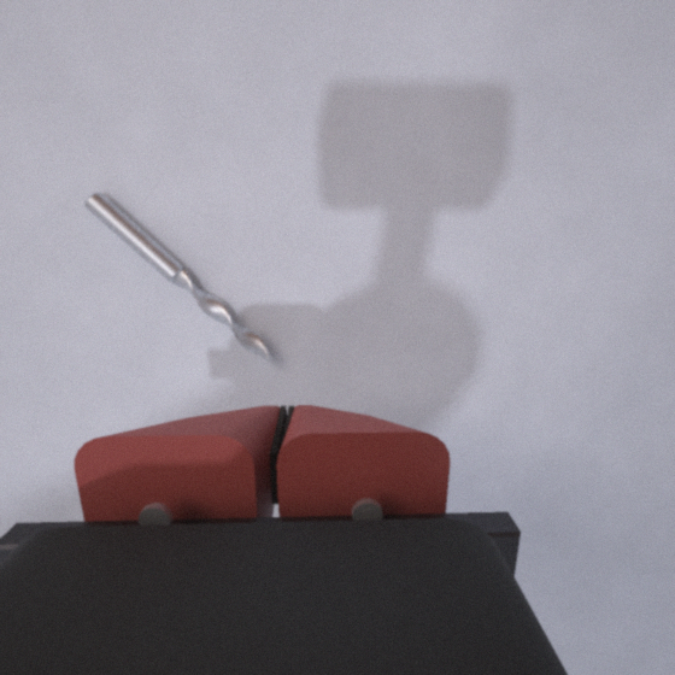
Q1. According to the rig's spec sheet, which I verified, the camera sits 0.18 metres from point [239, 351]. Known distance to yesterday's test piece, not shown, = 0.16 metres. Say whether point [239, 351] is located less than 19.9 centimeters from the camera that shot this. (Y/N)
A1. Y

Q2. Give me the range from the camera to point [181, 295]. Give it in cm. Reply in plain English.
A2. Depth: 17.2 centimeters.

